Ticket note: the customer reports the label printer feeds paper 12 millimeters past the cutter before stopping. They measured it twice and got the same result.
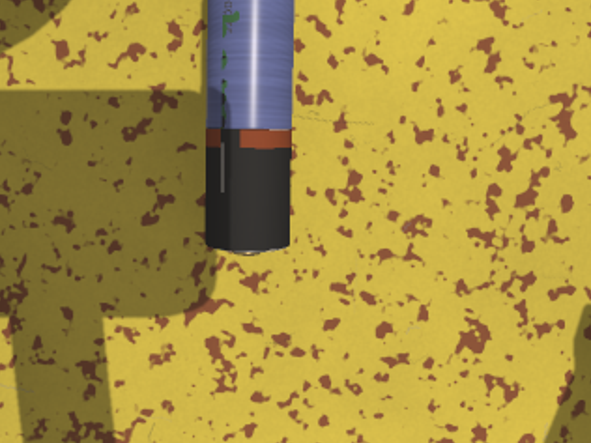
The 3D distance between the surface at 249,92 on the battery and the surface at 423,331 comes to 55 millimeters.
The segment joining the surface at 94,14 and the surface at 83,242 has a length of 40 millimeters.
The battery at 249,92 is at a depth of 123 millimeters.
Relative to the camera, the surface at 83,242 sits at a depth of 138 millimeters.
